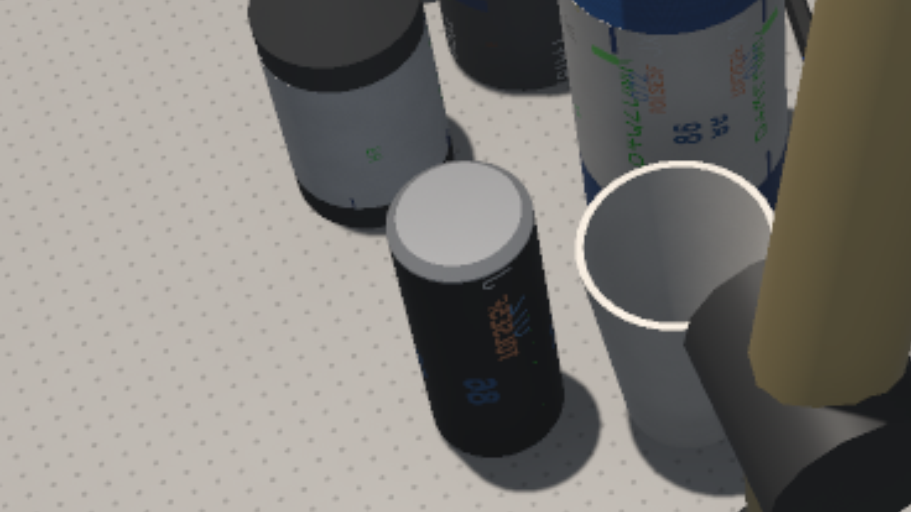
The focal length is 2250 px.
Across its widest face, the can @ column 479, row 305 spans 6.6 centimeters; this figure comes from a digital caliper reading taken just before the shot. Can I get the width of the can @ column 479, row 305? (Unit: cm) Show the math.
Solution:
Real size = 6.6 cm (given)
Answer: 6.6 cm
